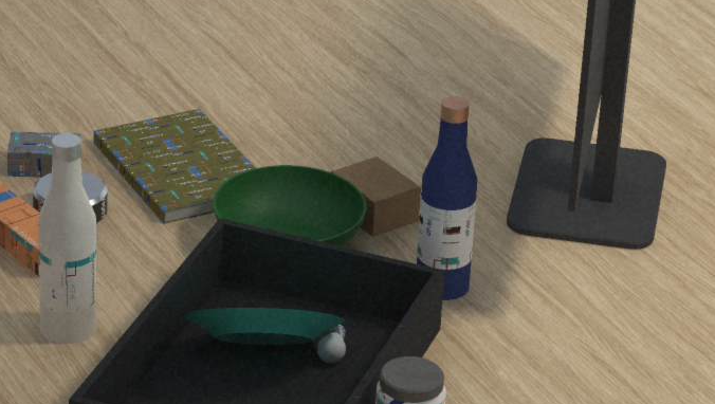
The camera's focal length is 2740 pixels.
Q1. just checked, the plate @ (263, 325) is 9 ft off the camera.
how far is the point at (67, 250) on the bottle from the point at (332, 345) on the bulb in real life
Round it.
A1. Straight line: 1 ft.

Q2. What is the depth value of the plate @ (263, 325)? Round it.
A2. It's 9 ft, as stated.

